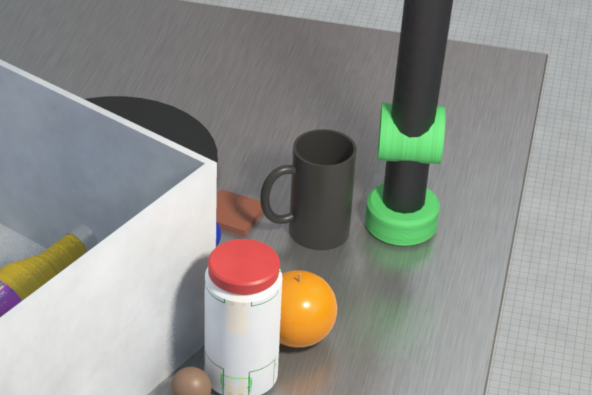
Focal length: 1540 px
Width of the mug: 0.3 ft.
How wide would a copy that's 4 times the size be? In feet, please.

1.2

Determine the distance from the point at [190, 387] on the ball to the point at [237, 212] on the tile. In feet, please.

1

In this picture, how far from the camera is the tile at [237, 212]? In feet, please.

5.3

